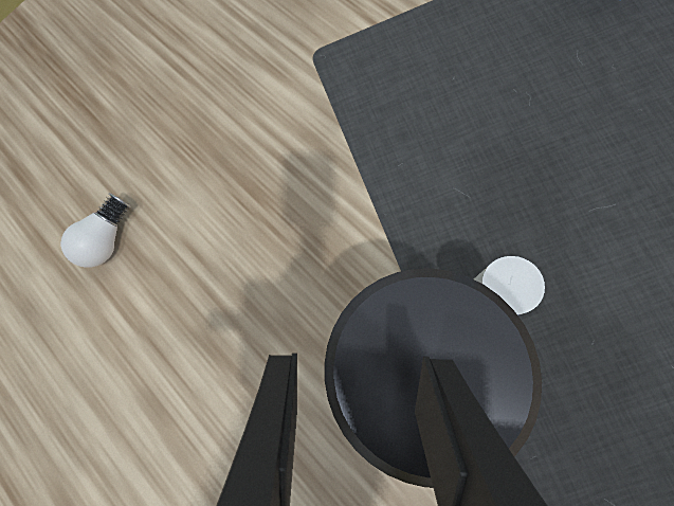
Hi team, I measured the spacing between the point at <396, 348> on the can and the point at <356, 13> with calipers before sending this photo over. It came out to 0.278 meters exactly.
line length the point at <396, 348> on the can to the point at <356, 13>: 0.278 meters
